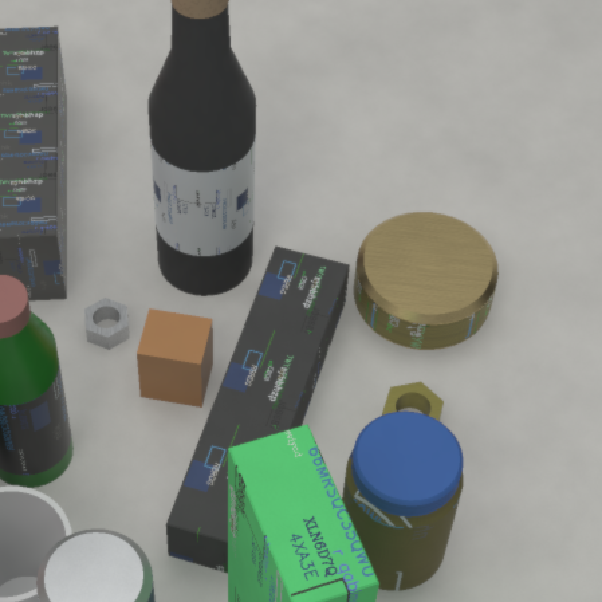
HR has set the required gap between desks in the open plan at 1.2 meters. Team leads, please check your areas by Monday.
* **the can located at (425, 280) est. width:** 0.082 meters.
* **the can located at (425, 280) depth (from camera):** 0.895 meters.
